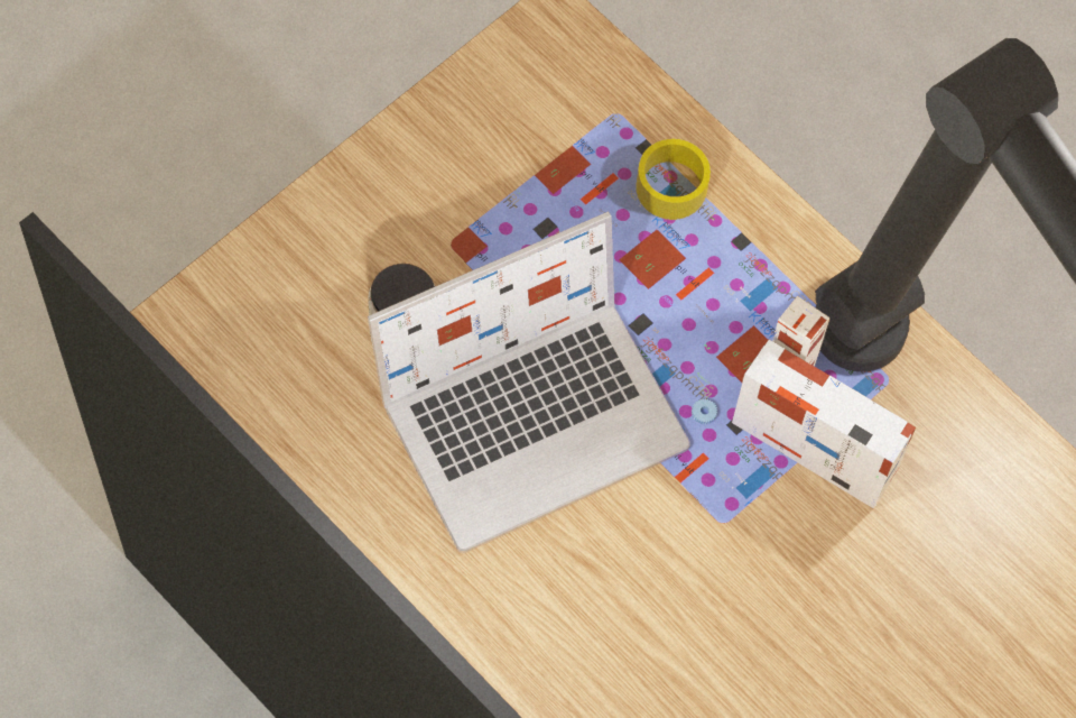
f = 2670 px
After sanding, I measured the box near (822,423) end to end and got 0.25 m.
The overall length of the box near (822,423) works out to 0.25 m.
